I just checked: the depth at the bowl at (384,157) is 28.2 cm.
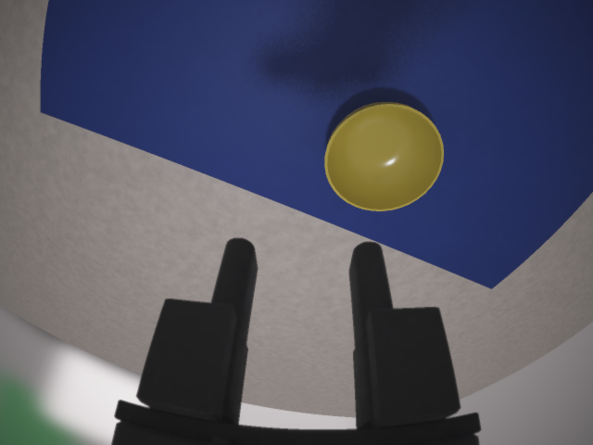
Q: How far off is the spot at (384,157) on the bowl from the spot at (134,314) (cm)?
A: 199
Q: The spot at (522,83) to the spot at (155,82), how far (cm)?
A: 36.3
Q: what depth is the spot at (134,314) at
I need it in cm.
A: 173
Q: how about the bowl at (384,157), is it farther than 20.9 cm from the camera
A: yes
